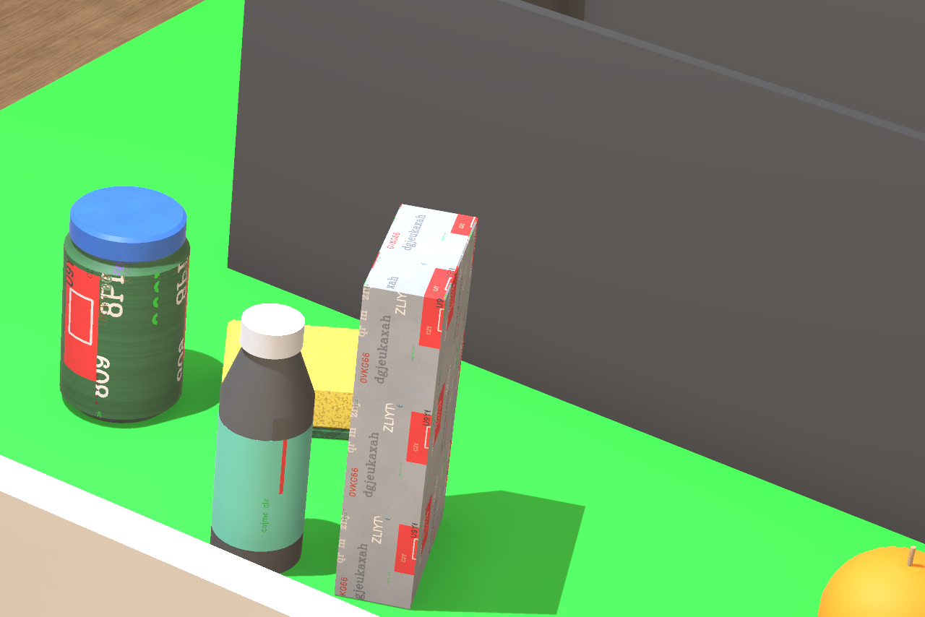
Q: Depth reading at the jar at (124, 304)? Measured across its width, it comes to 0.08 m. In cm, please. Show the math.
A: Real span = 8.0 cm, as given
Endpoints: (62, 302), (186, 307)
Span in pixels = √((186 − 62)² + (307 − 302)²) = 124 px
Focal length ≈ 2680 px
Depth = focal length × real span ÷ span in pixels = 2680 × 8.0 ÷ 124 = 172.9 cm
